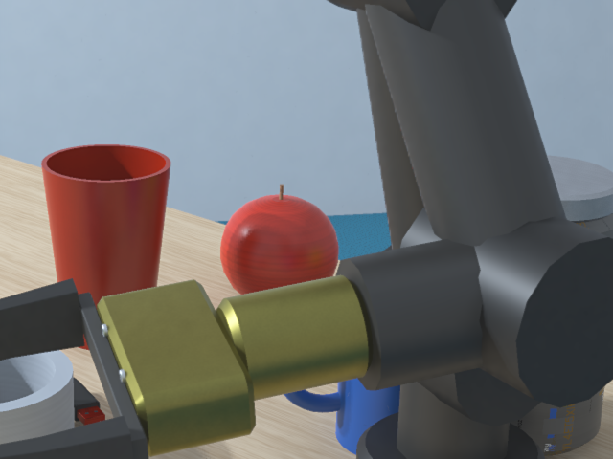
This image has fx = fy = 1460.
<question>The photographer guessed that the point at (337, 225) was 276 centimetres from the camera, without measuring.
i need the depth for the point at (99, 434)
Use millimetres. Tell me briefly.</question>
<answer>Measured from the camera, the point at (99, 434) is 503 millimetres away.</answer>
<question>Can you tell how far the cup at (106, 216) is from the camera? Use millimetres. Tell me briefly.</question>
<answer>The range from the camera to the cup at (106, 216) is 853 millimetres.</answer>
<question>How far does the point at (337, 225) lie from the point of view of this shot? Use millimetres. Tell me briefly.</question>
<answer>The z-distance from the camera to the point at (337, 225) is 3717 millimetres.</answer>
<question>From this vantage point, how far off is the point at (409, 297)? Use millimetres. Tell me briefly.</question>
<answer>Relative to the camera, the point at (409, 297) sits at a depth of 562 millimetres.</answer>
